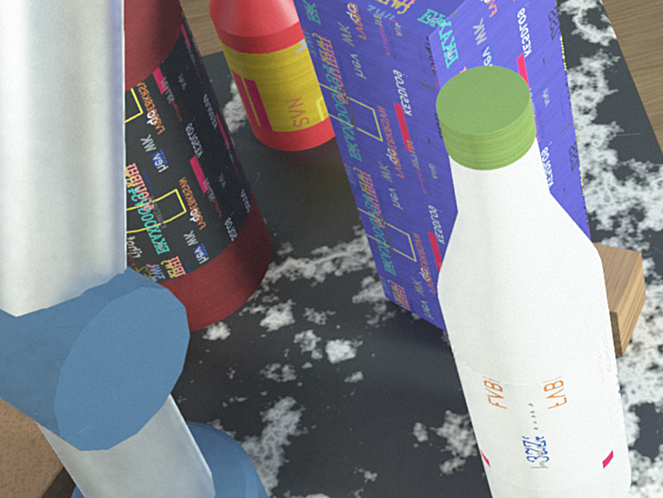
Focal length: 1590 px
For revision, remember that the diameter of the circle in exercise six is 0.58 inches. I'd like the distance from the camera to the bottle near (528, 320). 21.6 inches
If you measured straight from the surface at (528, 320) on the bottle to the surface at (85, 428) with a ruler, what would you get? 6.2 inches
